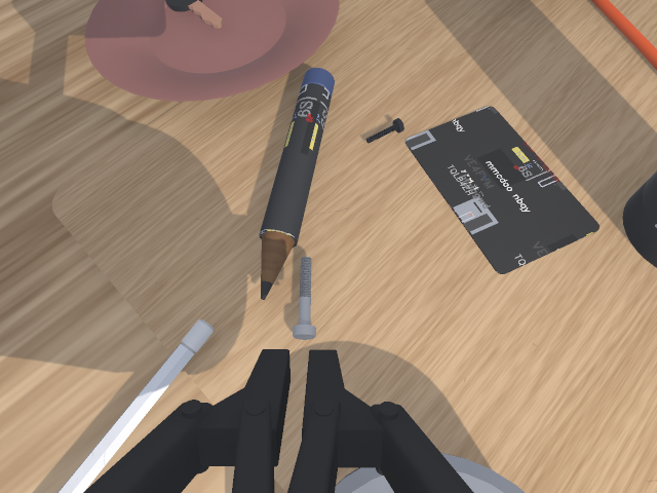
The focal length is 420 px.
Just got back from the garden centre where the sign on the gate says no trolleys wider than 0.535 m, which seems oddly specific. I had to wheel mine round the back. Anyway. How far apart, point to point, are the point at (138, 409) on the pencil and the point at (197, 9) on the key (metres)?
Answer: 0.242
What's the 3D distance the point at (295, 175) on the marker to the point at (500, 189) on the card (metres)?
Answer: 0.099
